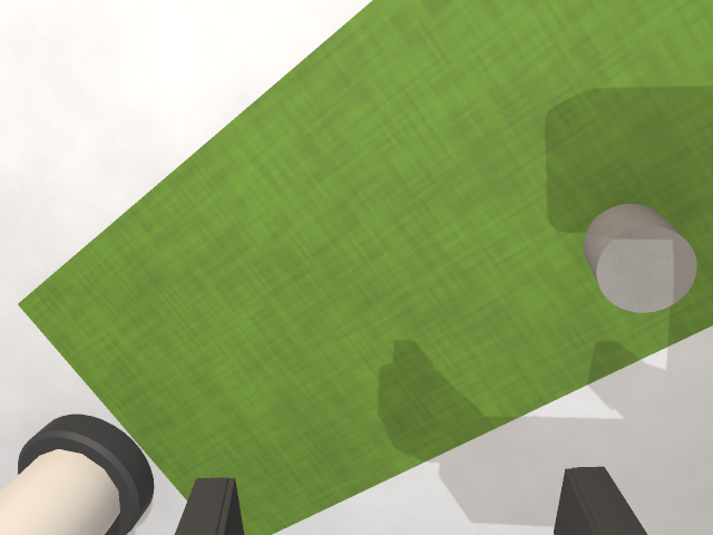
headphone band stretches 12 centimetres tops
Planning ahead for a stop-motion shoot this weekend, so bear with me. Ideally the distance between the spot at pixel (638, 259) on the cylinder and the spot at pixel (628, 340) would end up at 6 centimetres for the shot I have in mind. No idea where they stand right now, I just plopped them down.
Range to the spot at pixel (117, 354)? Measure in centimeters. 37.2
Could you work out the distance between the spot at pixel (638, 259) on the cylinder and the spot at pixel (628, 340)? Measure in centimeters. 6.8
